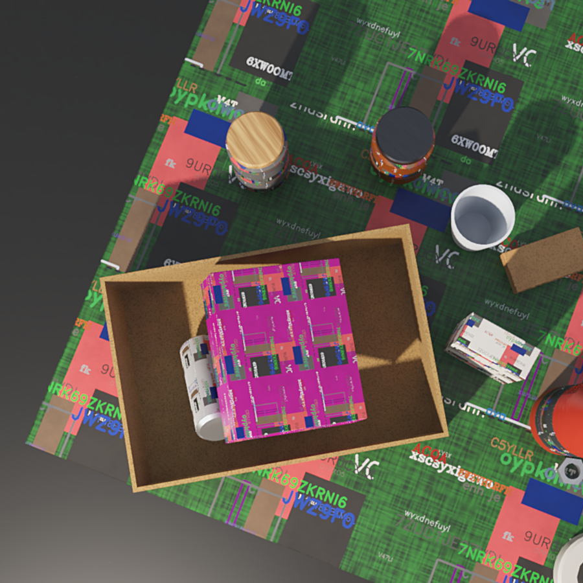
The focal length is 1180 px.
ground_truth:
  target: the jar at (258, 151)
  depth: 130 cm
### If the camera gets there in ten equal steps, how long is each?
13 cm

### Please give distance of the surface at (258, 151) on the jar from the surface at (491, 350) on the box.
33 cm

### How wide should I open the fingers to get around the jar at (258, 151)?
6 cm

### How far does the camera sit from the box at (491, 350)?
126 cm

